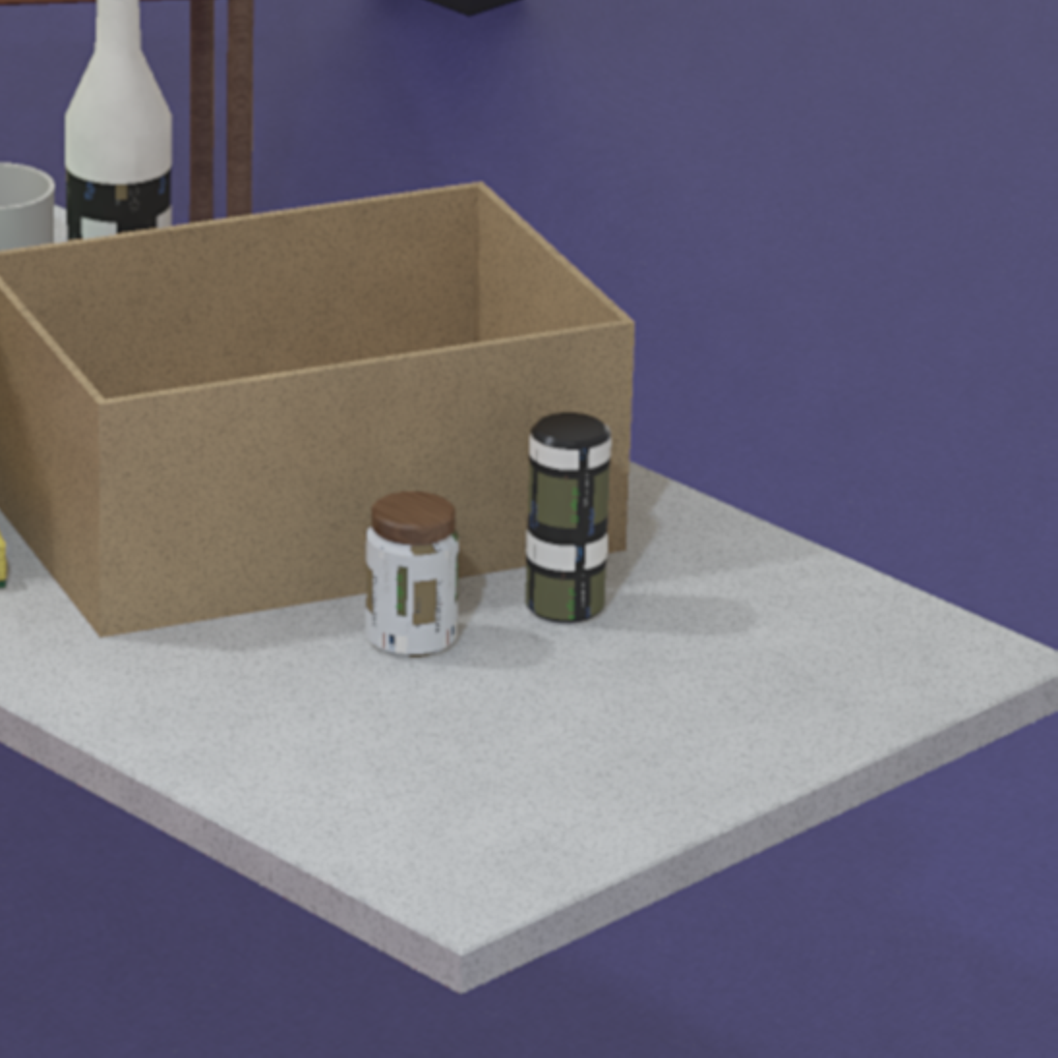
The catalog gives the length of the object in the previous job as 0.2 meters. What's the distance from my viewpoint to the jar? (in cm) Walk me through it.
Physical size ≈ 10.7 cm
Edge pixels: (411, 492), (411, 656)
Apparent size = 656 − 492 = 164 px
Focal length ≈ 5770 px
Depth = focal length × physical size / apparent size = 5770 × 10.7 / 164 = 376.5 cm
